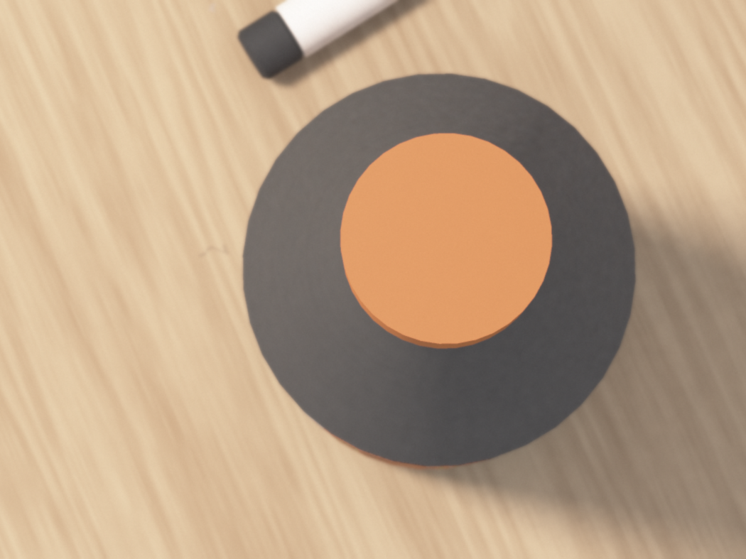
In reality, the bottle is 2.5 inches wide.
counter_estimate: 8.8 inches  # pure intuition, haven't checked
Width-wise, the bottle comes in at 2.5 inches.
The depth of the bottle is 14.6 inches.
